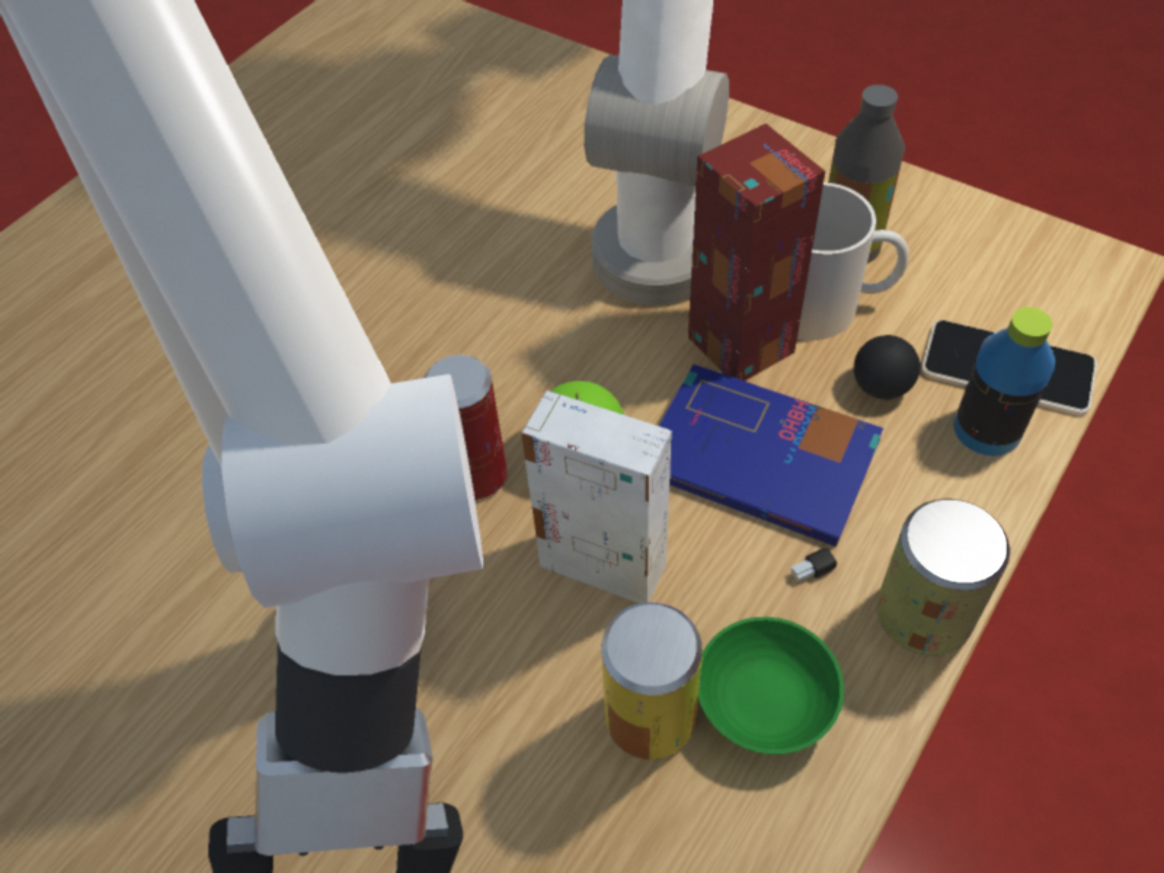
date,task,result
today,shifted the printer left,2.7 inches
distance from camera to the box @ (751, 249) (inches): 34.2
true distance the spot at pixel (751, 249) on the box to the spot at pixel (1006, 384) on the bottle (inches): 8.9
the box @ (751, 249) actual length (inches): 9
